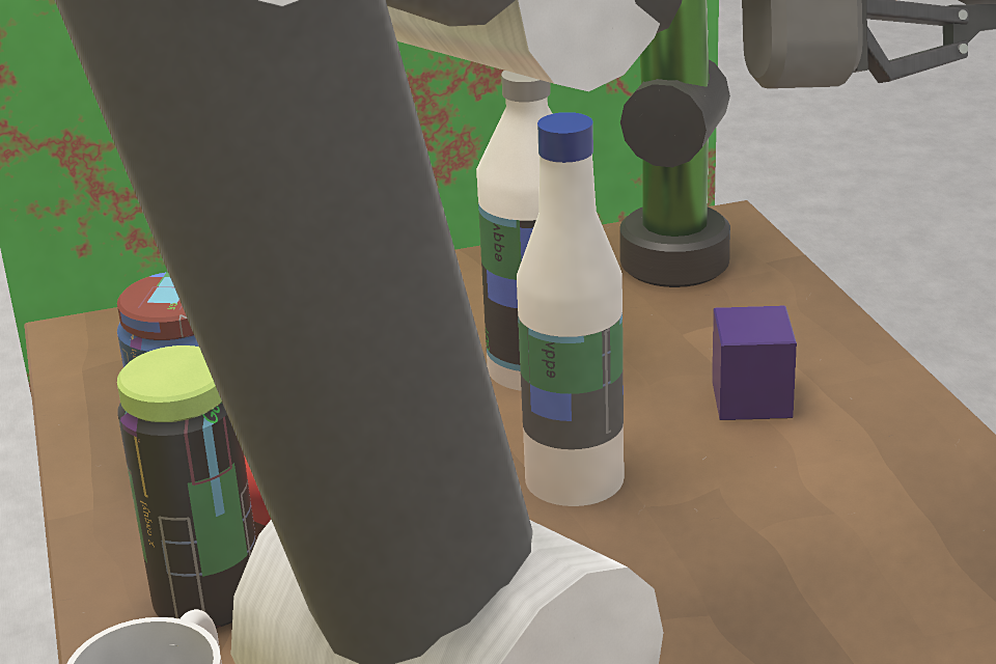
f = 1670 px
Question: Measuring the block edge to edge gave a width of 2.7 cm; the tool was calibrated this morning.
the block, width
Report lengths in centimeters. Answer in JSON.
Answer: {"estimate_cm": 2.7}

